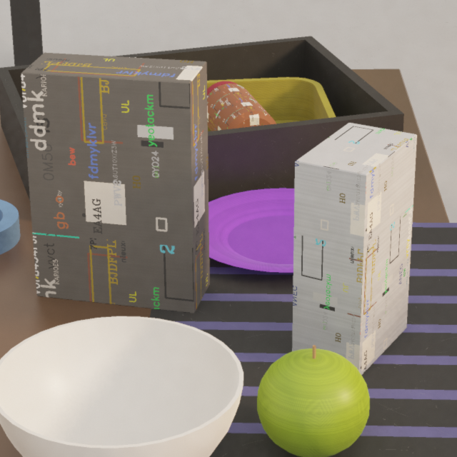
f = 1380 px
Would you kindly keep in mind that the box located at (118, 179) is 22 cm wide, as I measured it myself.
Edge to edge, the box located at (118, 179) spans 22 cm.
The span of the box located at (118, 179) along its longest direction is 31 cm.
